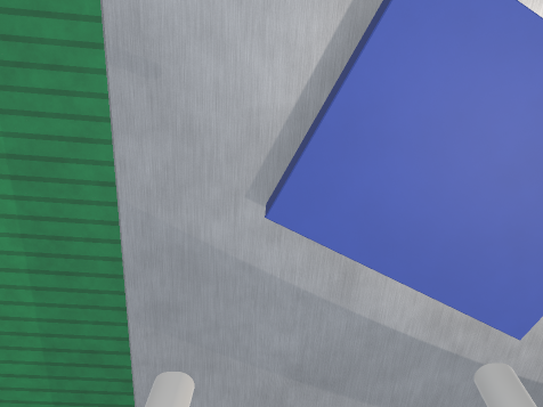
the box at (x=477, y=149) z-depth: 264 millimeters.
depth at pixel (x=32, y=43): 989 millimeters.
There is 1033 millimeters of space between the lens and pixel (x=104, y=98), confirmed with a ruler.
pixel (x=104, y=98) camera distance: 1033 millimeters.
